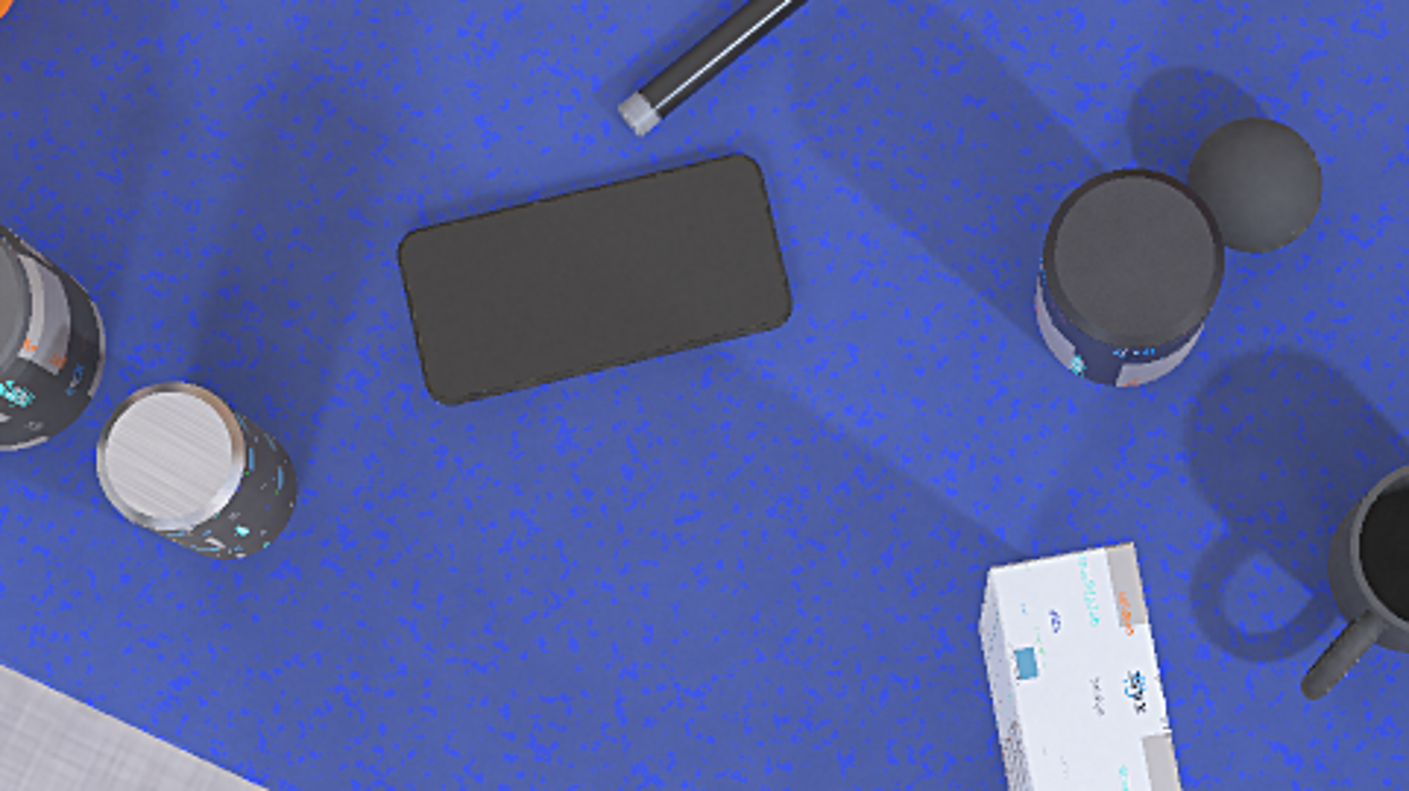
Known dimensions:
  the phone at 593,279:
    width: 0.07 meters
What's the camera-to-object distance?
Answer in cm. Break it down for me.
Actual span ≈ 7.0 cm (your figure)
Opposite edges: (573, 191), (615, 368)
Span in pixels = sqrt((615 - 573)^2 + (368 - 191)^2) = 182 px
Focal length ≈ 4180 px
Distance = focal length * actual span / span in pixels = 4180 * 7.0 / 182 = 160.8 cm
